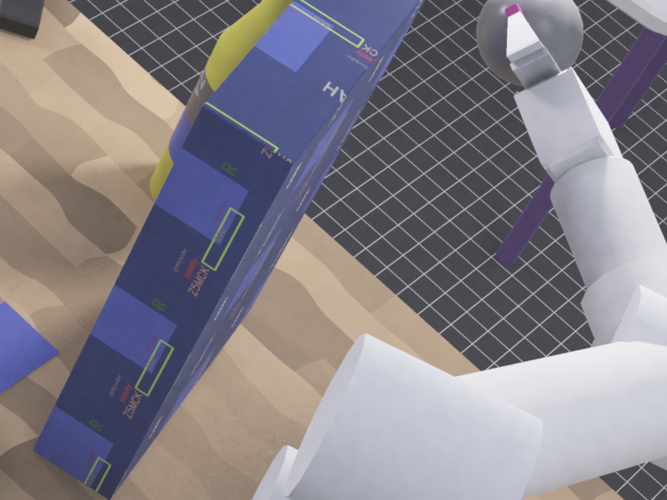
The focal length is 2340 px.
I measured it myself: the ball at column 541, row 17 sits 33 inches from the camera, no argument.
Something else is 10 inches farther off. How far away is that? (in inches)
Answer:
43 inches
